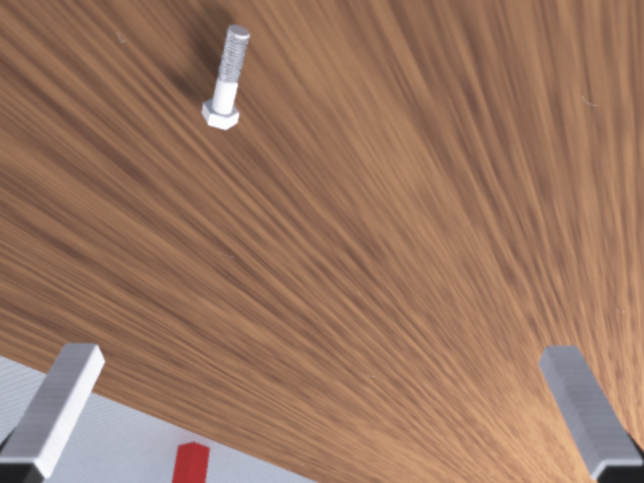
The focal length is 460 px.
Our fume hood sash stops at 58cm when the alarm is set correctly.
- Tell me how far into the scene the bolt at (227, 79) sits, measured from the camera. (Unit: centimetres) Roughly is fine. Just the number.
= 17
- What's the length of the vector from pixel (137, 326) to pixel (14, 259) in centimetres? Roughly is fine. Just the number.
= 9
